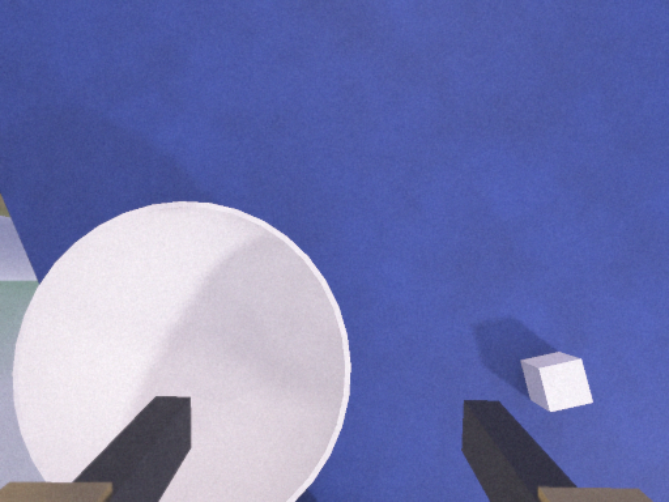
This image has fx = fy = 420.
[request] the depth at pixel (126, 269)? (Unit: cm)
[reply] 27 centimetres
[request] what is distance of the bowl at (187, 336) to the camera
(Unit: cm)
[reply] 30 centimetres
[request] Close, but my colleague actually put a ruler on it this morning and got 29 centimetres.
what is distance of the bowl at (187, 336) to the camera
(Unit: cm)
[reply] 29 centimetres
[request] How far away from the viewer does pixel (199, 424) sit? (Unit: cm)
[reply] 28 centimetres
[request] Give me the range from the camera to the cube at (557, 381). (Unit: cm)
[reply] 26 centimetres
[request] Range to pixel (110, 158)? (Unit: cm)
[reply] 31 centimetres
